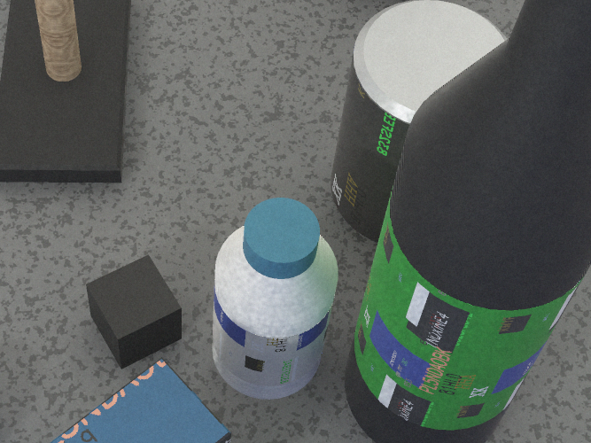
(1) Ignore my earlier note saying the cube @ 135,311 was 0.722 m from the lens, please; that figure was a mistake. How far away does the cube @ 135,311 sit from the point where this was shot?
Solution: 0.523 m
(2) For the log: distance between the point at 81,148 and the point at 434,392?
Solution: 0.227 m
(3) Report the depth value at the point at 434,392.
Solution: 0.465 m
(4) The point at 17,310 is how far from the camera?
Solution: 0.553 m
